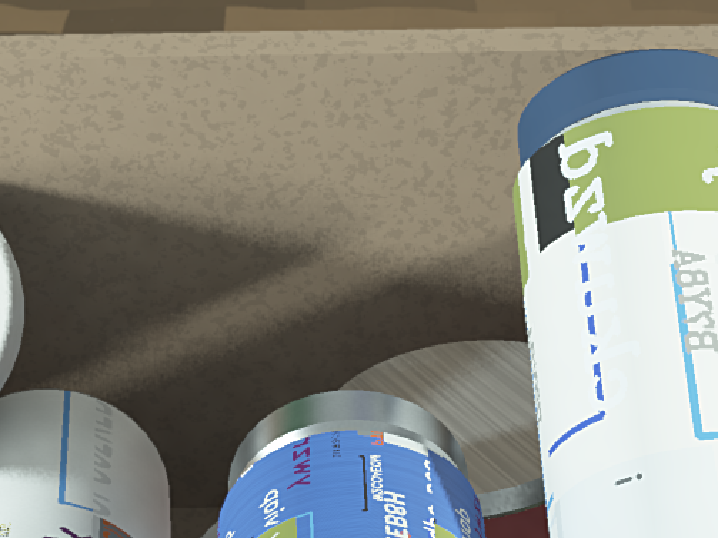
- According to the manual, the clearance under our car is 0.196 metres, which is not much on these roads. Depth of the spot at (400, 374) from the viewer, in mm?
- 691 mm
